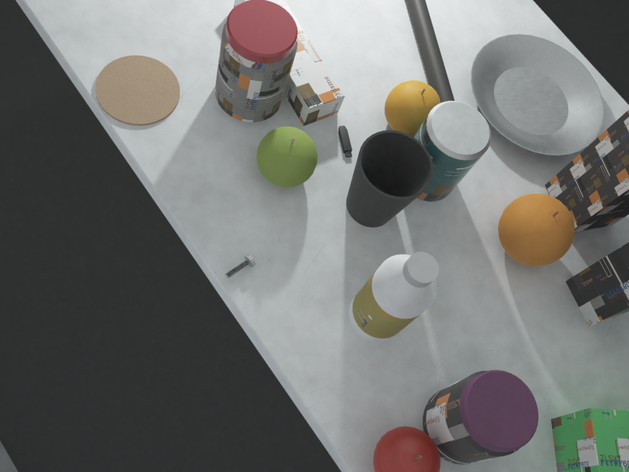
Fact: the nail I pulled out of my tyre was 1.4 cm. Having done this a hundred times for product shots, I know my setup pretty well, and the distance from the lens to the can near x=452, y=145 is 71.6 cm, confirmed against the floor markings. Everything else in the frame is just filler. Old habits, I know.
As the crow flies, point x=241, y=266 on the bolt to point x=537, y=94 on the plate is 47.7 cm.
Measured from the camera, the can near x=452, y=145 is 71.6 cm away.
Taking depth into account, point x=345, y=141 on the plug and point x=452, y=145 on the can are 14.8 cm apart.
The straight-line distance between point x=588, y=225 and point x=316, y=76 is 37.6 cm.
